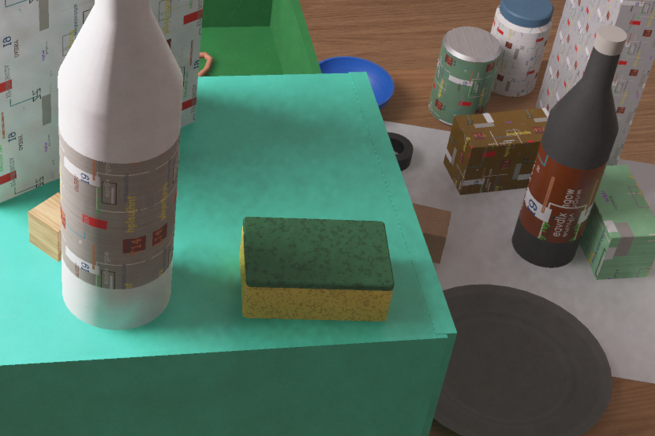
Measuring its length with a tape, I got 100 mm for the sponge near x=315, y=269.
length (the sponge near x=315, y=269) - 100 mm.
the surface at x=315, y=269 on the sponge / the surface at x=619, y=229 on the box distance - 665 mm.
